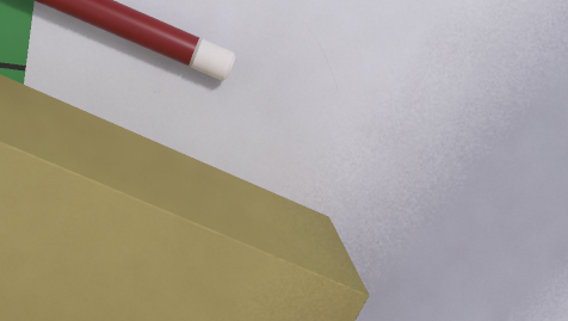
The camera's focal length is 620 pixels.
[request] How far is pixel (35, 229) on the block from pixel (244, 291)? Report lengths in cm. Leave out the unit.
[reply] 5.2
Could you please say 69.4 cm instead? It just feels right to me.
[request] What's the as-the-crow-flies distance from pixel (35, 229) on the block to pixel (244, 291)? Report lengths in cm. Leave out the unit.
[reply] 5.2
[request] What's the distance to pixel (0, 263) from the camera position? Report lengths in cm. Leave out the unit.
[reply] 14.2
